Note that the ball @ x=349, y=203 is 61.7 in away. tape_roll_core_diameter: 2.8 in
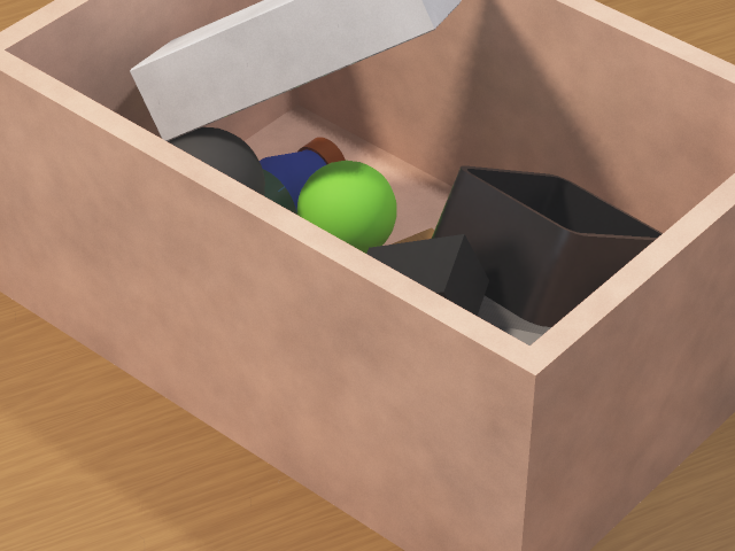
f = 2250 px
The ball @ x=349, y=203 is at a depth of 61.7 in.
